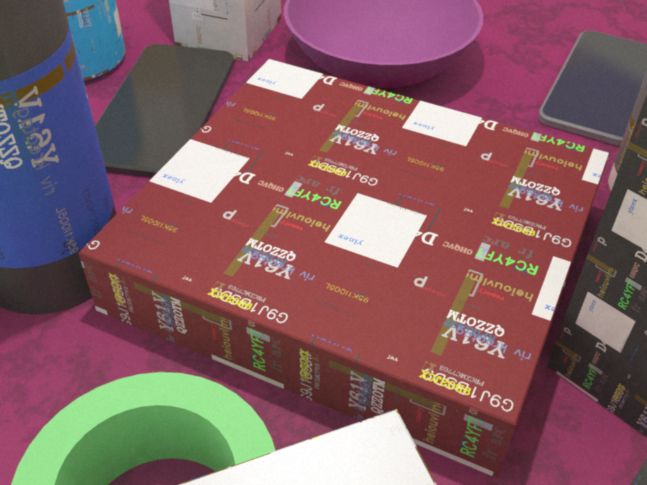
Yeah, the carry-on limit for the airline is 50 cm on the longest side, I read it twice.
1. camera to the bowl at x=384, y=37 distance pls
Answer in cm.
65.8 cm
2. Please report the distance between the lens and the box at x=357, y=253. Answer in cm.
41.4 cm
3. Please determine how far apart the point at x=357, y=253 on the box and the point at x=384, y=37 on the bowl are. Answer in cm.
30.7 cm
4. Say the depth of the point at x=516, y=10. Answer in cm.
70.2 cm
